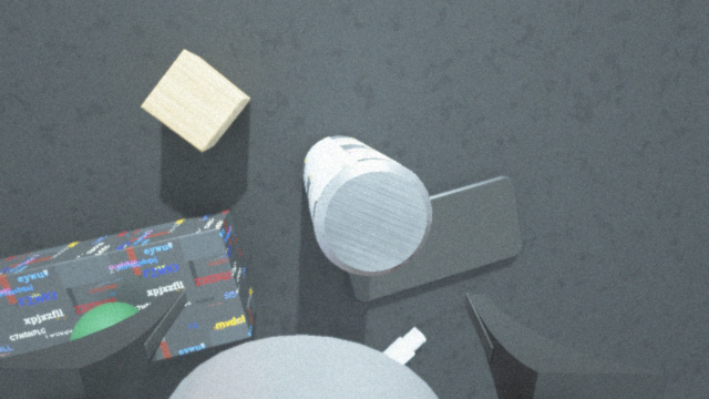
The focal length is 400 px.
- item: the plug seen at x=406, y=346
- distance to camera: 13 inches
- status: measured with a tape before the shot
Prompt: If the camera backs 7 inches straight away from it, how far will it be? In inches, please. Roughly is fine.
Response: 20 inches

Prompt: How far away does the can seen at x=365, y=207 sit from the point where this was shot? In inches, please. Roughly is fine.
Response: 7 inches

